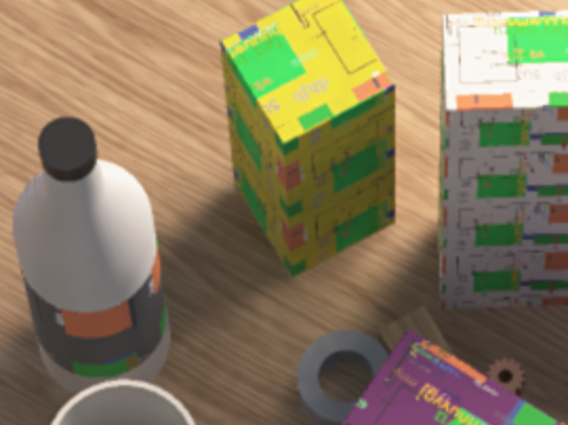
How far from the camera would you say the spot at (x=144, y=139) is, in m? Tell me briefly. 2.54 m or so.
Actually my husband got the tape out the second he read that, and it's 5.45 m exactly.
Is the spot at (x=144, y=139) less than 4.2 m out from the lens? Nope.
